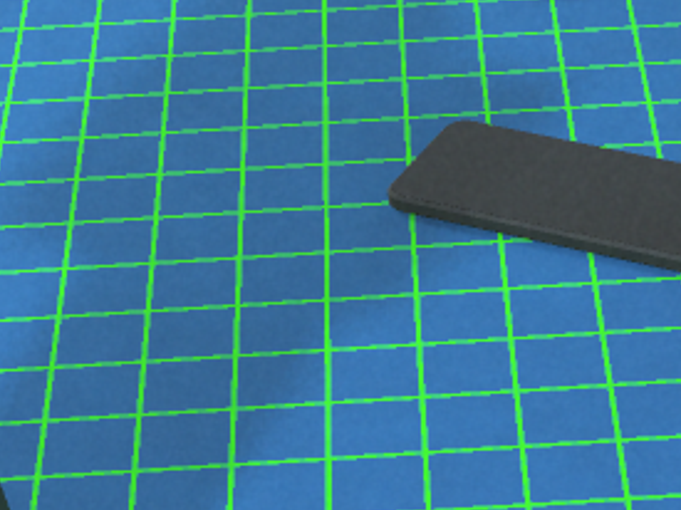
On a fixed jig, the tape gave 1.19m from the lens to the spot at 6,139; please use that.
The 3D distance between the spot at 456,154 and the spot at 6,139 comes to 0.18m.
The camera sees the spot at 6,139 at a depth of 1.19m.
